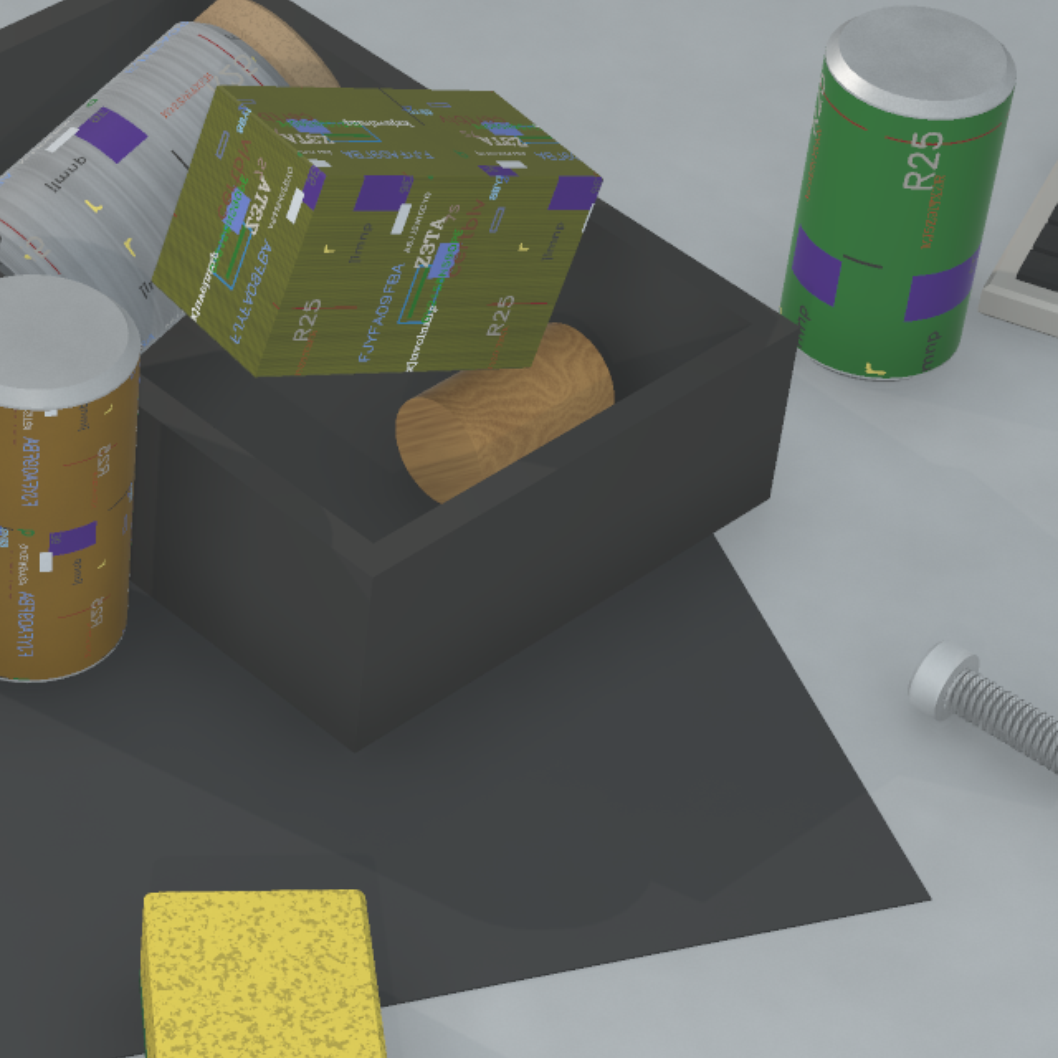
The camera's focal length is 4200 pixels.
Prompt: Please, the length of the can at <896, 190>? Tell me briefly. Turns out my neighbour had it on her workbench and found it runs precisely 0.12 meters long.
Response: From what you told me, 0.12 meters.

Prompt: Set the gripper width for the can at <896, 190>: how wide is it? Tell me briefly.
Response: 0.06 meters

